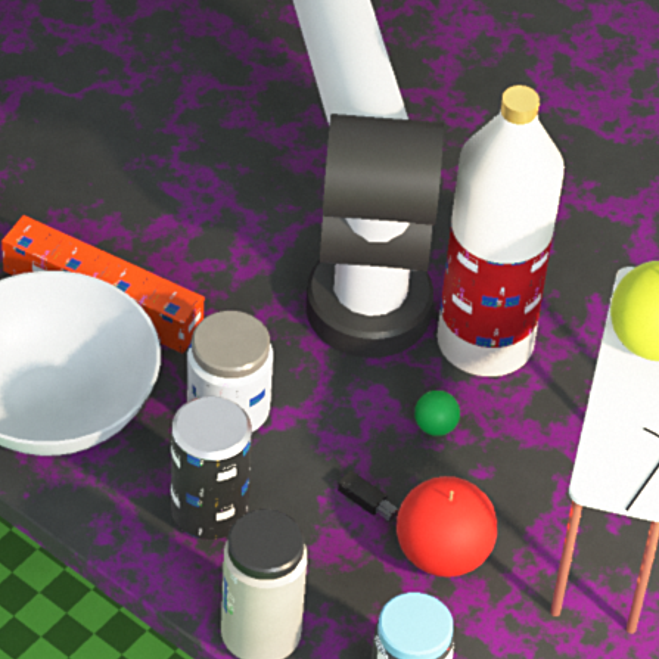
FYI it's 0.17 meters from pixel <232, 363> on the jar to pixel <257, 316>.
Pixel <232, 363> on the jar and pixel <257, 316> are 0.17 meters apart.
